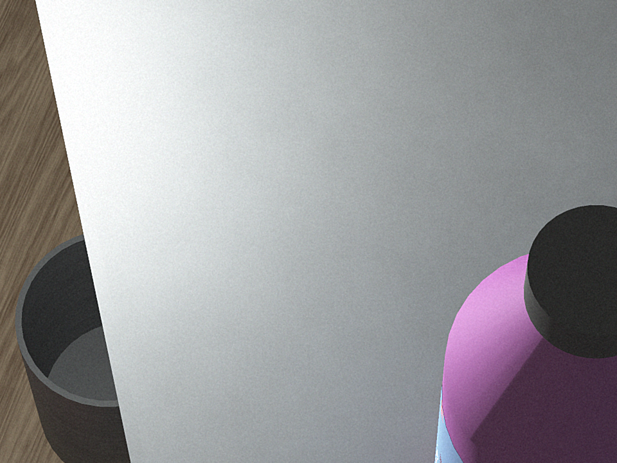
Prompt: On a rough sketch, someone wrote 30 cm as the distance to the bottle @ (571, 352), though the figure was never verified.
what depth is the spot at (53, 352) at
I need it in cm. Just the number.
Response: 140.1

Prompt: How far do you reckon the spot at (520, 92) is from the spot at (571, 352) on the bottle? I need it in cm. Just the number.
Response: 23.2

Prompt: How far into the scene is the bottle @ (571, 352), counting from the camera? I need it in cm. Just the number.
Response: 59.6

